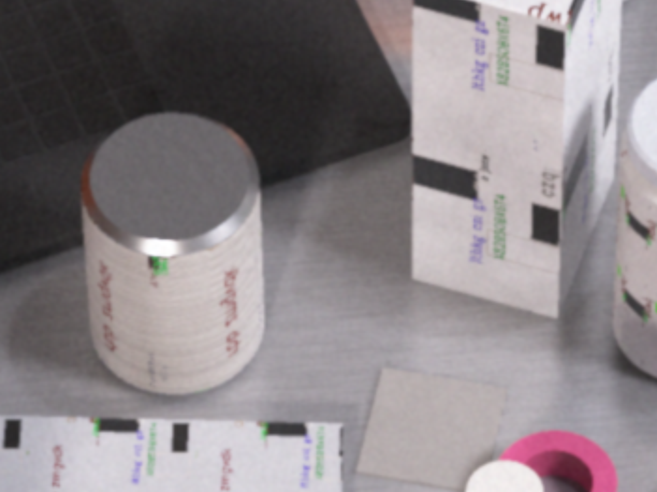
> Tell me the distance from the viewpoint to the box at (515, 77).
2.64 meters
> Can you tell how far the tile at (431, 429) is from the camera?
2.73 meters
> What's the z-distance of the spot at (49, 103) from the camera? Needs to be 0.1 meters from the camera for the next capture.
2.82 meters
